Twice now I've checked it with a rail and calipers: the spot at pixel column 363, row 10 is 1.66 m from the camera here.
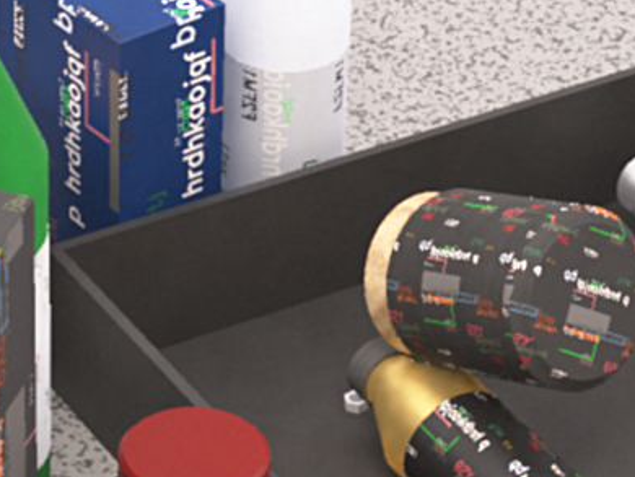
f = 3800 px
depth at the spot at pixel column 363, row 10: 1.66 m.
